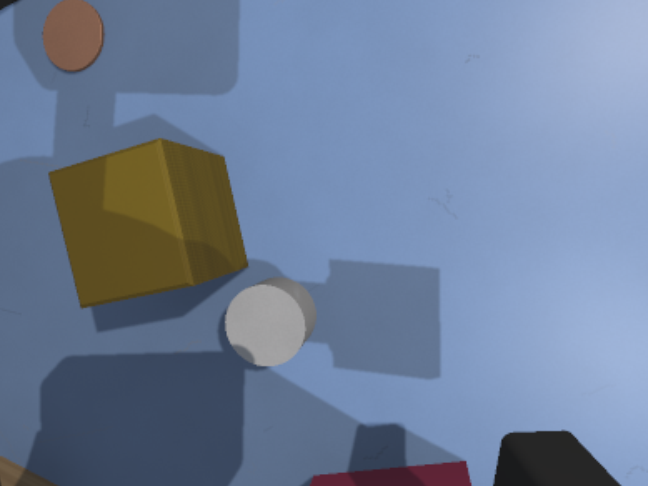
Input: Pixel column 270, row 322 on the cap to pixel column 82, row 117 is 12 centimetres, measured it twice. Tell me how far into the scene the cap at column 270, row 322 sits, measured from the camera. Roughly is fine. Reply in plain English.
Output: The depth is 18 centimetres.
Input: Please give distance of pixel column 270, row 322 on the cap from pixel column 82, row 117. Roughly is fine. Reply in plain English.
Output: From what you told me, 12 centimetres.
